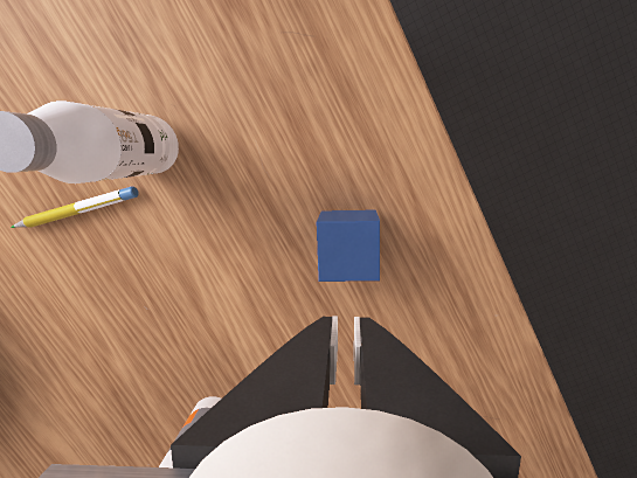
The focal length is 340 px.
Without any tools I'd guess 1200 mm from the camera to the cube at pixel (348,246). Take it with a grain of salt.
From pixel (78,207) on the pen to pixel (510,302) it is 394 mm.
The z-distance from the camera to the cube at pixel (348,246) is 258 mm.
